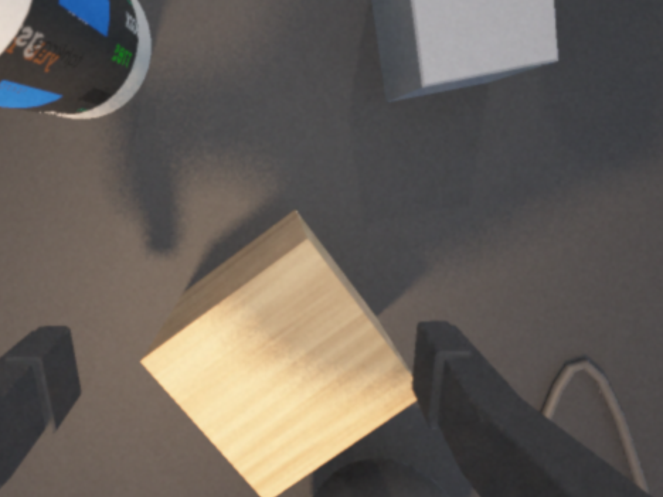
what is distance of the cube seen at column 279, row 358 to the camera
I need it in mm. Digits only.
118
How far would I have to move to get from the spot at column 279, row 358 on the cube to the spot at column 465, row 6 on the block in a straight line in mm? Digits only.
111
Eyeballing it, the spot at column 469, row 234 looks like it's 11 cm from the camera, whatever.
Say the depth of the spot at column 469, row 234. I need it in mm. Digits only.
178
